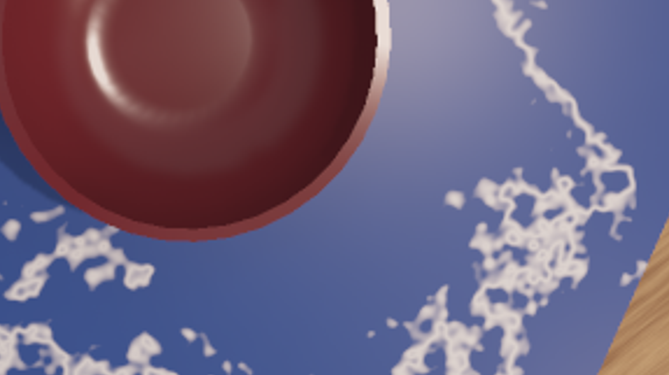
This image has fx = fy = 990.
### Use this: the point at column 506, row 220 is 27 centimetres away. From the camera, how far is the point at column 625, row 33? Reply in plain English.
26.7 centimetres.

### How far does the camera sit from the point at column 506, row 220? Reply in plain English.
Depth: 27 centimetres.

